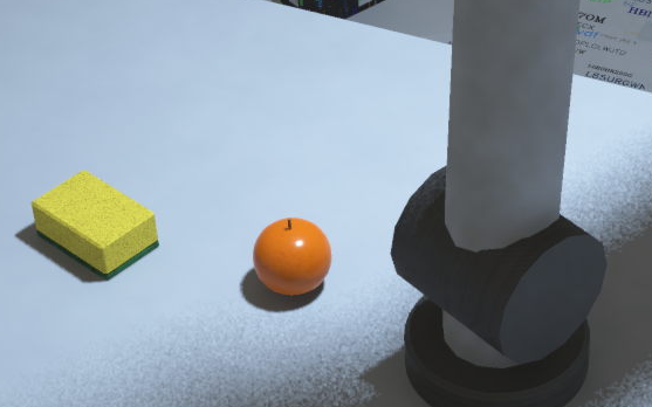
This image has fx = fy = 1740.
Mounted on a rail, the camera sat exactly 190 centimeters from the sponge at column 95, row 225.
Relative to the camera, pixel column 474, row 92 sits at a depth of 151.7 centimeters.
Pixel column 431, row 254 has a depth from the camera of 165.1 centimeters.
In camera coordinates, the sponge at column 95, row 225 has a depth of 190 centimeters.
